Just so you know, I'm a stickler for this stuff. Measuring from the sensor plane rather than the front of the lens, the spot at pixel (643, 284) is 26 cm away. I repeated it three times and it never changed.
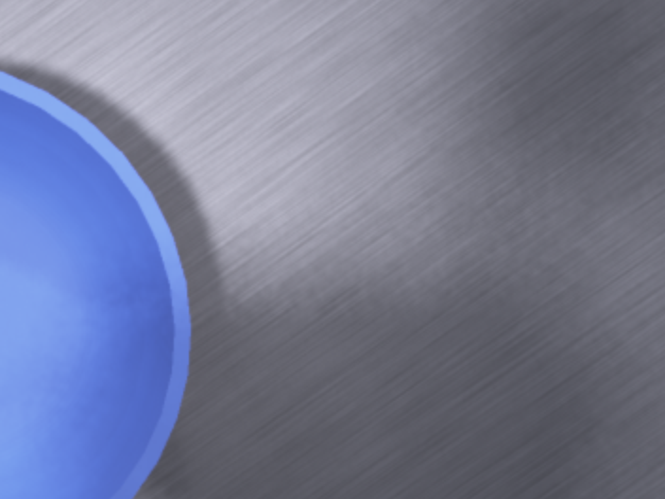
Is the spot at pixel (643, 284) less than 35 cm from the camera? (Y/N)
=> Y
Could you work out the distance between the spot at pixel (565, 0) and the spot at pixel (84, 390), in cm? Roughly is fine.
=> 13 cm
